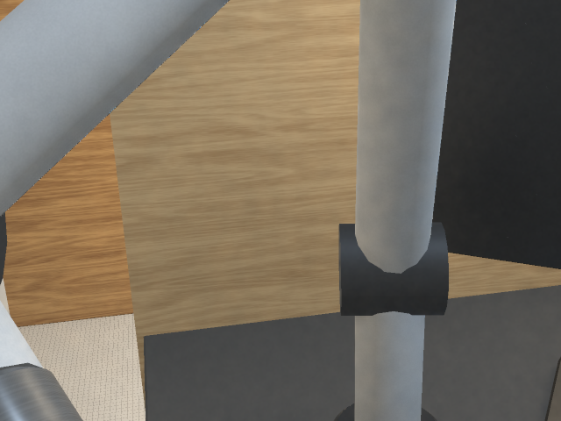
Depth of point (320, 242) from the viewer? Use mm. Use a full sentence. The z-distance from the camera to point (320, 242) is 776 mm.
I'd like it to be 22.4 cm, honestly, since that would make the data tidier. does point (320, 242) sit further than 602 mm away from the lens Yep.
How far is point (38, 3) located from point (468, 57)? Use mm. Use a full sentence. The 3D distance between point (38, 3) and point (468, 57) comes to 347 mm.
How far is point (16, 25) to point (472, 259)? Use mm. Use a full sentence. The distance from point (16, 25) to point (472, 259) is 664 mm.
